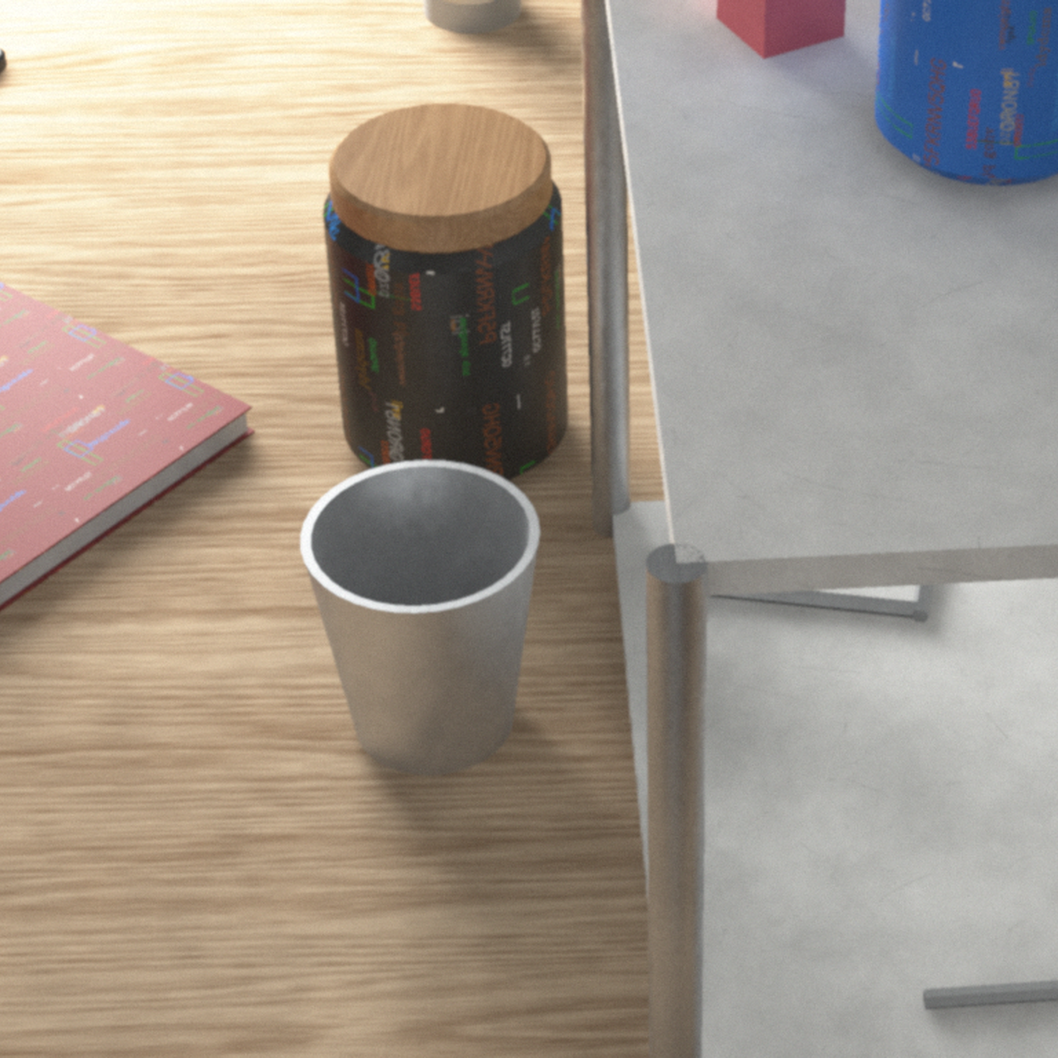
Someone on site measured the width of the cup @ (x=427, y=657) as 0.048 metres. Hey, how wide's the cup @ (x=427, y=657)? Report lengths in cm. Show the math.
Real size ≈ 4.8 cm (given)
No estimate is needed, so the answer is 4.8 cm.
